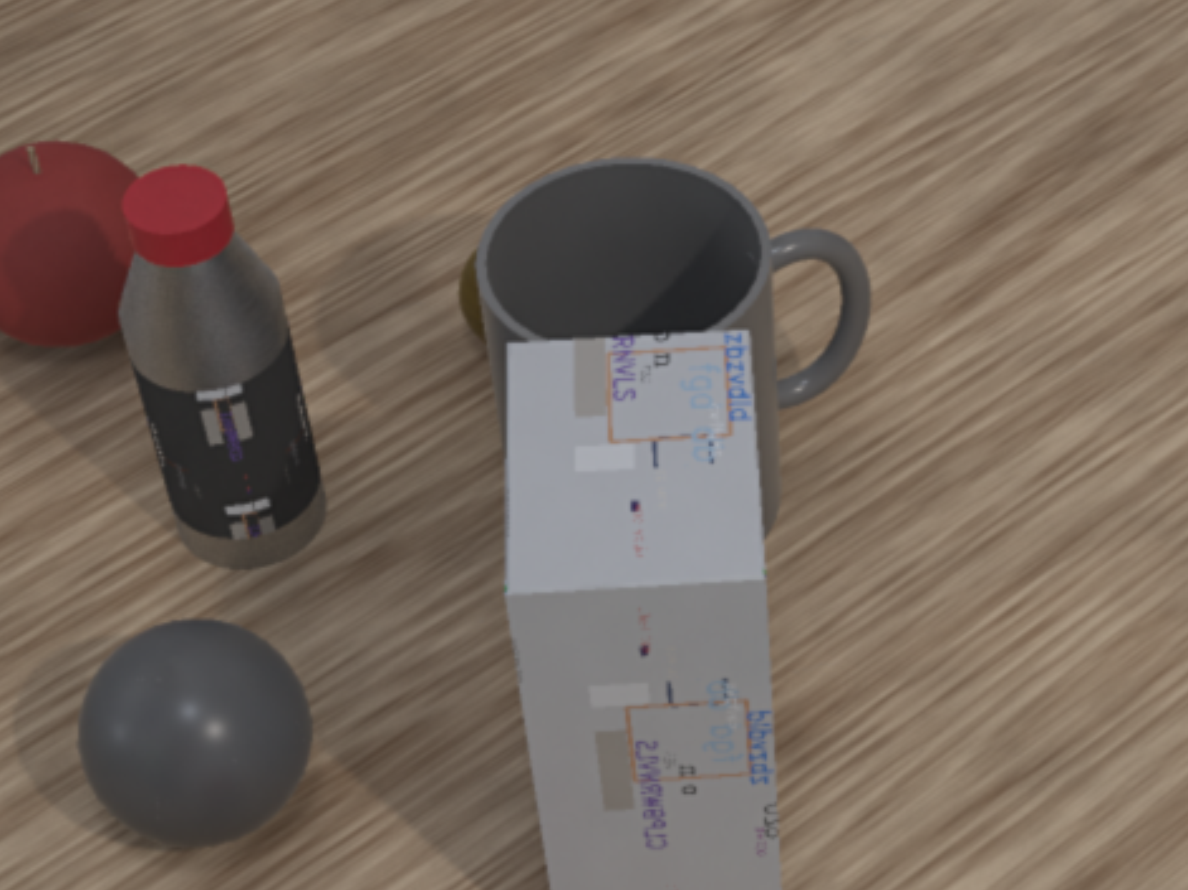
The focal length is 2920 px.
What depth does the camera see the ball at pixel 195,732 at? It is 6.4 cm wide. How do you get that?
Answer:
Physical size ≈ 6.4 cm (from the question)
Opposite edges: (79, 733), (311, 733)
Apparent size = 311 − 79 = 232 px
Depth = focal length × physical size ÷ apparent size = 2920 × 6.4 ÷ 232 = 80.6 cm
